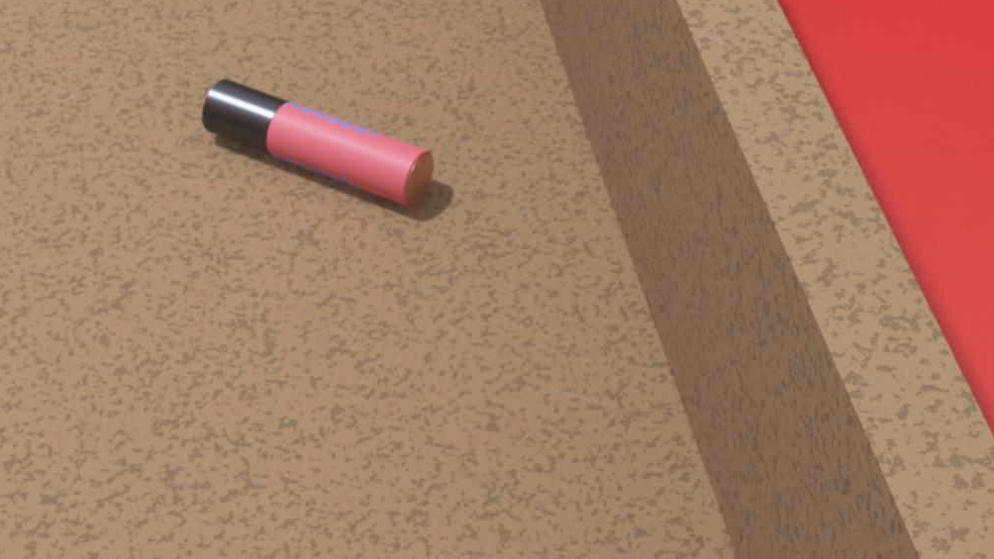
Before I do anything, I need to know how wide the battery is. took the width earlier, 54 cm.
I think there's been a mix-up: it looks like 1 cm, not 54 cm.
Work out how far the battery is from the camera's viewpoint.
approx. 33.5 cm
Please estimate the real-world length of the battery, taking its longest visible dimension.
approx. 4.5 cm
